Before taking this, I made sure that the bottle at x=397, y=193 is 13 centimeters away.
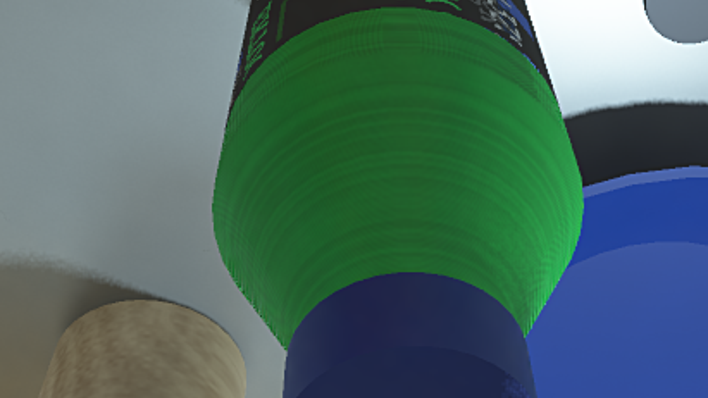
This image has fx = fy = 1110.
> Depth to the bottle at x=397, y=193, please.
13 centimeters
